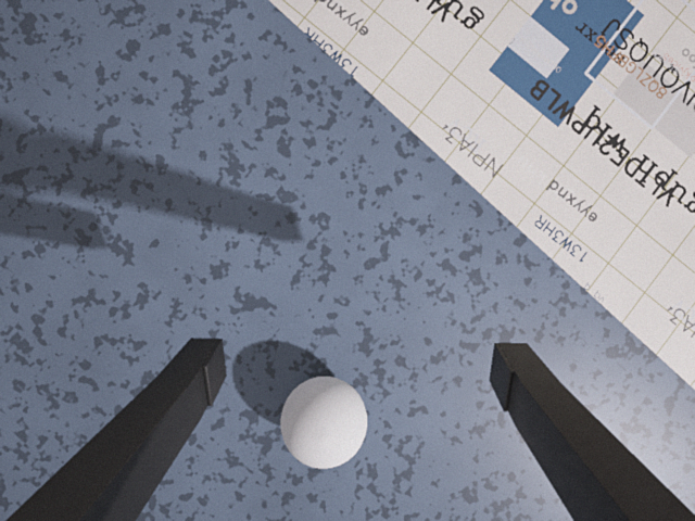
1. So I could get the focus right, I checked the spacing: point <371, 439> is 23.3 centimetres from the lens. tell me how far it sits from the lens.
23.3 centimetres
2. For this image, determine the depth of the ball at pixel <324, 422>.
approximately 19 centimetres
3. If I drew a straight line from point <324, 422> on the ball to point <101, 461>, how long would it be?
approximately 10.9 centimetres
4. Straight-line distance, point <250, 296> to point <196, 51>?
approximately 13.6 centimetres
